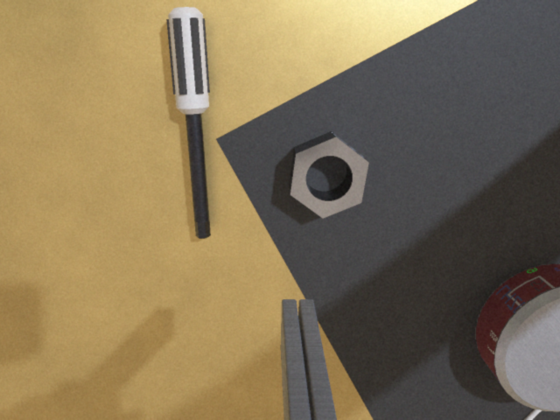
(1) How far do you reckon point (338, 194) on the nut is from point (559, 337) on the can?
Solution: approx 5.8 in
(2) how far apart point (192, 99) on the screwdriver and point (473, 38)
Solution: My estimate is 5.9 in.
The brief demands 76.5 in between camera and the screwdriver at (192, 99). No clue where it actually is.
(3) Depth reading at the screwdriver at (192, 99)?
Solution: Roughly 9.5 in.
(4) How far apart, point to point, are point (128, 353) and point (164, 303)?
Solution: It comes to 1.8 in.
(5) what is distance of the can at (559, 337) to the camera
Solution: Looks like 10.6 in.
